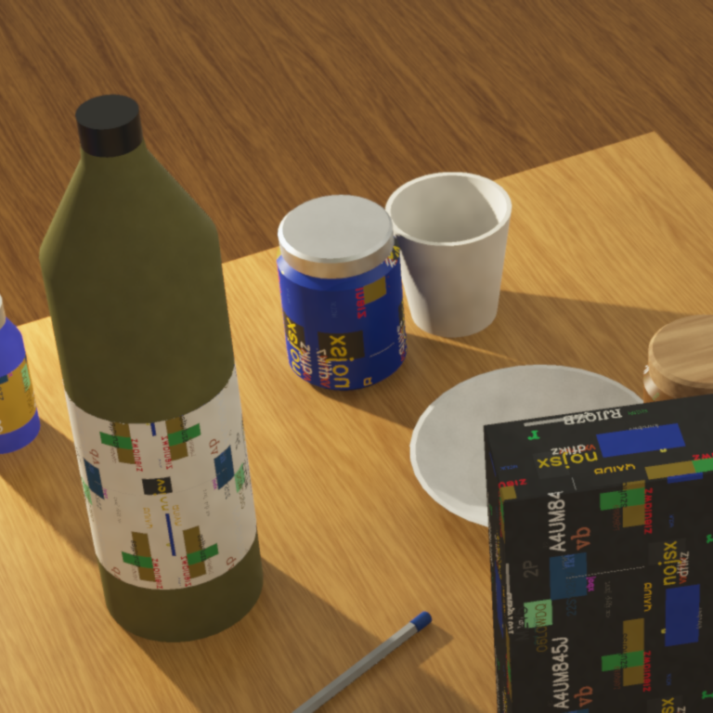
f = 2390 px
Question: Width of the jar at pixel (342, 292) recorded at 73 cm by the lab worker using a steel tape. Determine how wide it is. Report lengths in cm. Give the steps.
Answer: 73 cm can't be right, so I'll go by the picture.
Distance ≈ 141.5 cm
Endpoints: (280, 297), (402, 288)
Apparent size = sqrt((402 - 280)^2 + (297 - 288)^2) = 122 px
True size = distance * apparent size / focal length = 141.5 * 122 / 2390 = 7.2 cm
